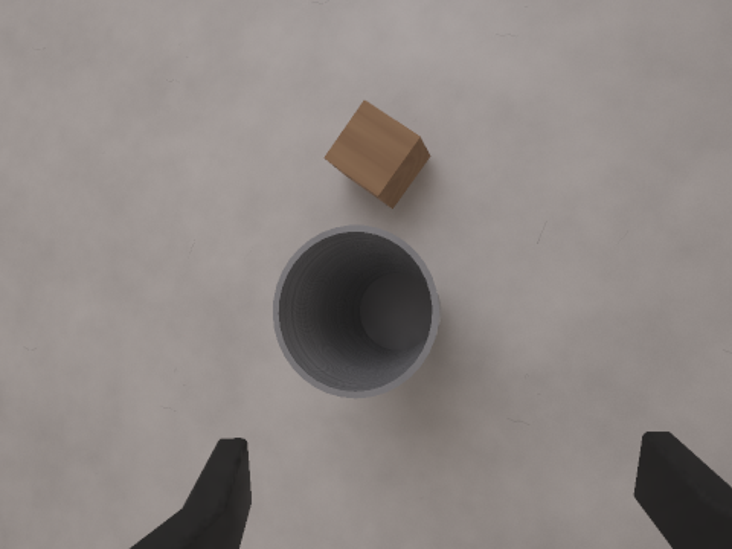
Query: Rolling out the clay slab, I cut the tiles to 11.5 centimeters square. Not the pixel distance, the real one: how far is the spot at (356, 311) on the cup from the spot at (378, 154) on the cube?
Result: I get 9.7 centimeters.
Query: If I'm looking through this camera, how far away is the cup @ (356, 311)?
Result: The cup @ (356, 311) sits about 34.4 centimeters away.
